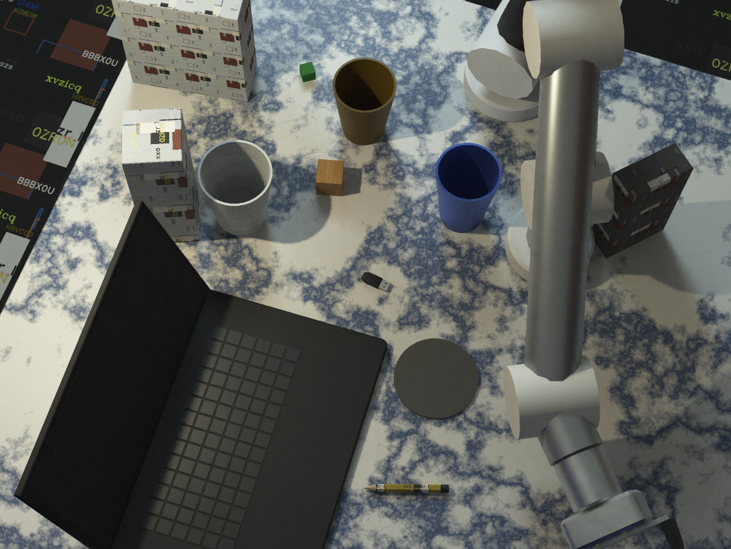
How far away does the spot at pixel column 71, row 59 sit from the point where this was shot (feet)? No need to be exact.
9 ft.
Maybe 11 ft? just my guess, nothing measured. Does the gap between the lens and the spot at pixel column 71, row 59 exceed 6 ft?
Yes.
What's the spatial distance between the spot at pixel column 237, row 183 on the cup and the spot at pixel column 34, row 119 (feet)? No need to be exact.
4 ft.
